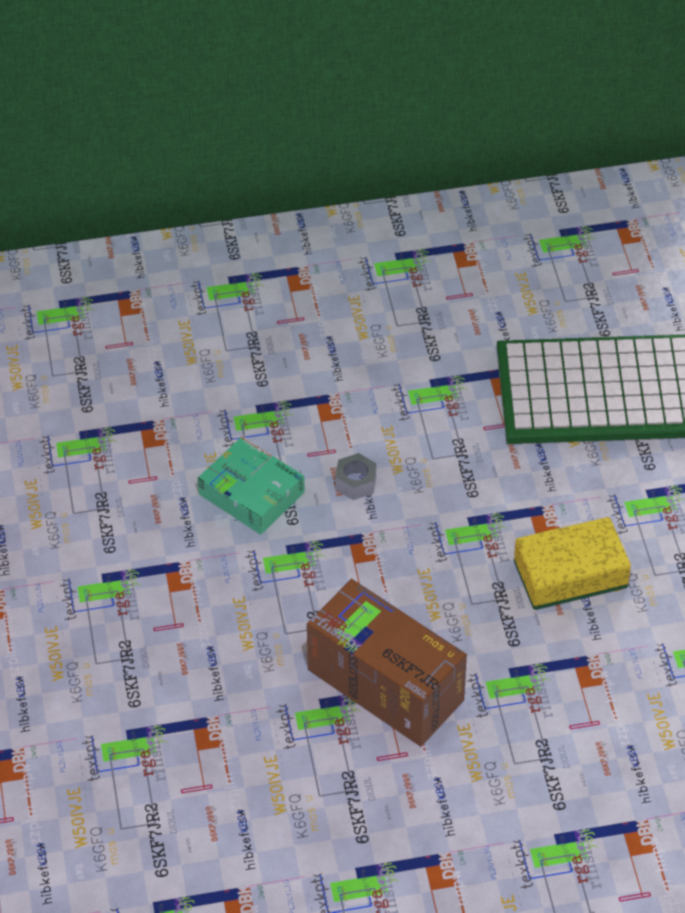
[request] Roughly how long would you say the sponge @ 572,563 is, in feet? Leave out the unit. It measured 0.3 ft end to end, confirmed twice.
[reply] 0.3
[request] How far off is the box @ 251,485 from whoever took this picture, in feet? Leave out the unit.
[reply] 7.1
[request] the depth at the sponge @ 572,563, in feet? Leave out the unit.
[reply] 6.9
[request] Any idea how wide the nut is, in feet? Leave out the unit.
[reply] 0.1
